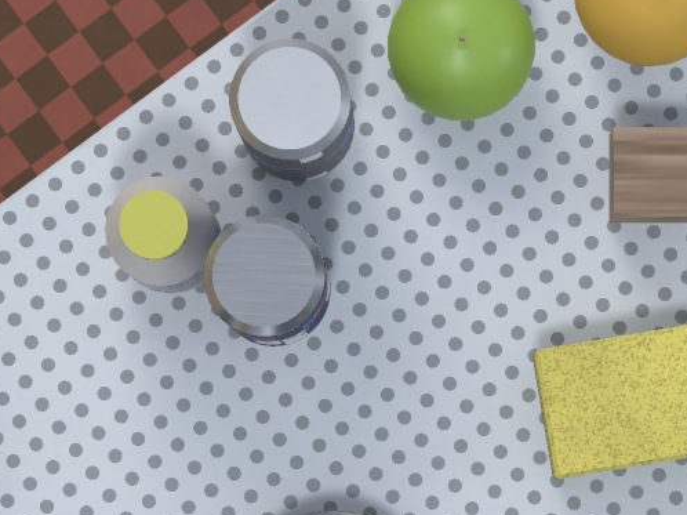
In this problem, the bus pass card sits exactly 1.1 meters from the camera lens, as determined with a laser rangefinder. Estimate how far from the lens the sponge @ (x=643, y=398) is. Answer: About 1.8 meters.
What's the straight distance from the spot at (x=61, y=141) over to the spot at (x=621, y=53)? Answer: About 0.9 meters.
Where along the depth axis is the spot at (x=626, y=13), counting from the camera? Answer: About 1.8 meters.
